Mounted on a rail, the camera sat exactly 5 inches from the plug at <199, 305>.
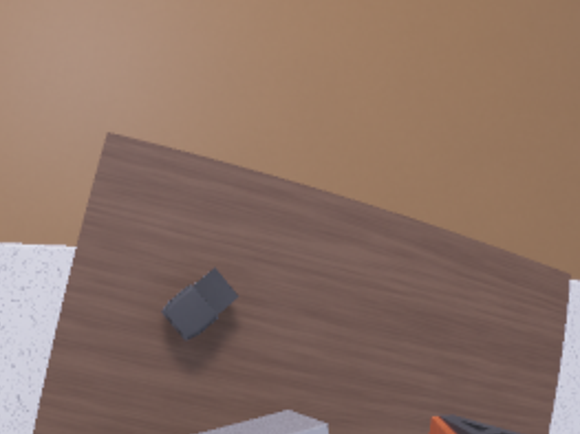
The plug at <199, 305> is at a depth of 5 inches.
